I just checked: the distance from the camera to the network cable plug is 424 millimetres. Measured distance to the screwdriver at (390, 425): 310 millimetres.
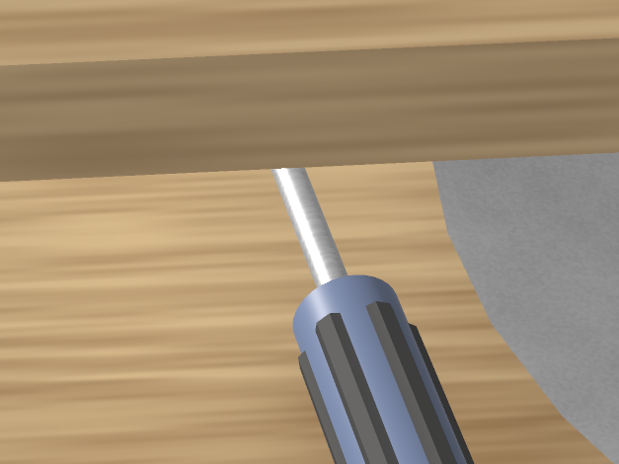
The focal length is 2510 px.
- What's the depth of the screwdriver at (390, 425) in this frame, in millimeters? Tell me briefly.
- The answer is 310 millimetres.
